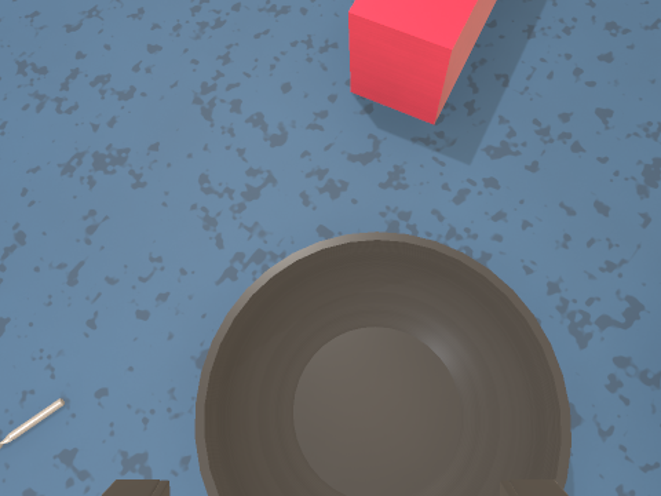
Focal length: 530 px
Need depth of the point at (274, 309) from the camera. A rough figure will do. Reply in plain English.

The depth is 0.19m.

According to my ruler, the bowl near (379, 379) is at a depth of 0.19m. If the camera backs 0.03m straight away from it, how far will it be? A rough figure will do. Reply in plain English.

It works out to 0.22m.

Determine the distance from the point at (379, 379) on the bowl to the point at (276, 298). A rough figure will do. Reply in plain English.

I get 0.05m.

